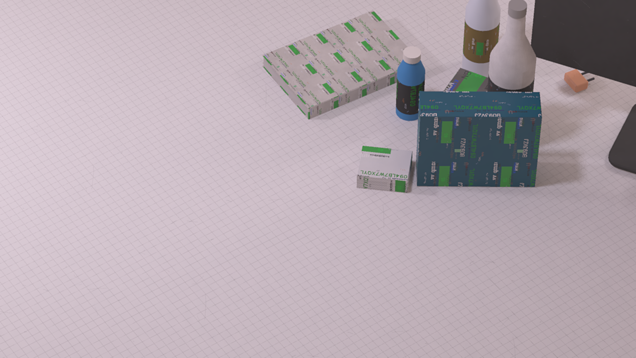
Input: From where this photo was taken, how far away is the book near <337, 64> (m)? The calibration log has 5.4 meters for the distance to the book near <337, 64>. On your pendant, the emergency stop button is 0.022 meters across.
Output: 5.4
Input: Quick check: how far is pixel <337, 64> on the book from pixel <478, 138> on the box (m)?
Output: 0.5
